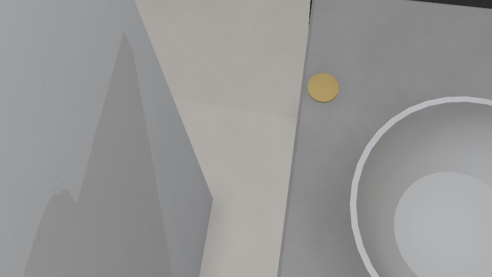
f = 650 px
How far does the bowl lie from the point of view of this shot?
13.6 inches

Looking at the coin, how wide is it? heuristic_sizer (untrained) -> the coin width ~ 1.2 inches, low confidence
0.7 inches

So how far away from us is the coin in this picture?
15.1 inches

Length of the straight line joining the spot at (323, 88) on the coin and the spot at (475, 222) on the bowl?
4.4 inches

